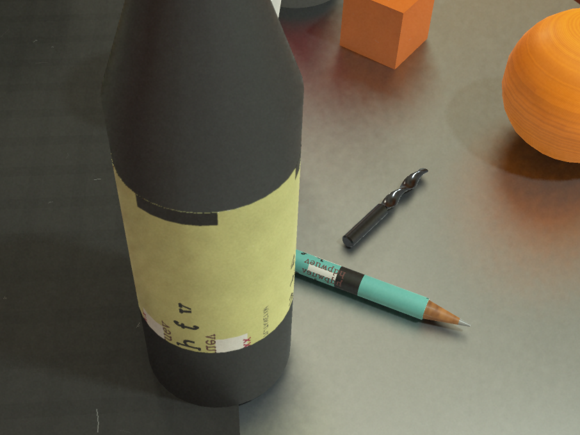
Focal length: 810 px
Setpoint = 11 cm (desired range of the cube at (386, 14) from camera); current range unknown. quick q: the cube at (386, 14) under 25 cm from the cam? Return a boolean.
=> False
